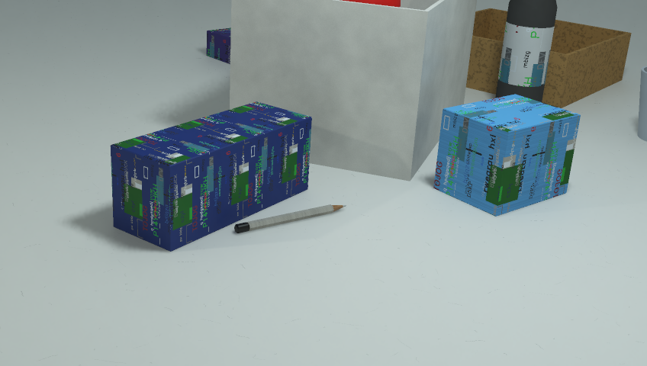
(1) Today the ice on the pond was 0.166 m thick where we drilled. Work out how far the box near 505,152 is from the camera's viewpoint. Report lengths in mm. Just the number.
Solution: 739
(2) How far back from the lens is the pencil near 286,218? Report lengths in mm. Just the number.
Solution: 718
